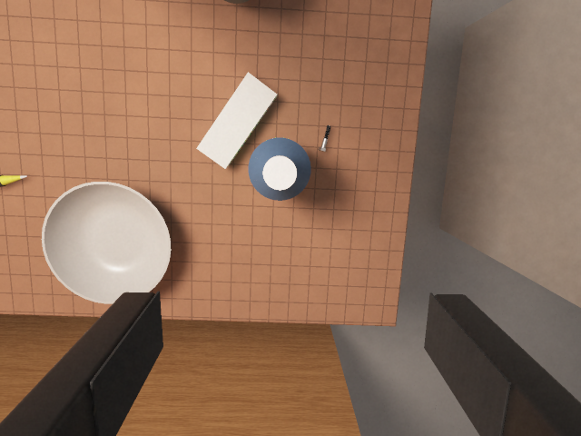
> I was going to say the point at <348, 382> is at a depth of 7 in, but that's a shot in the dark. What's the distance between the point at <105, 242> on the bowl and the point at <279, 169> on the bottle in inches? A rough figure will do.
11
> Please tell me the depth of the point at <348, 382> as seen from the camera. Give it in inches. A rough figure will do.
52
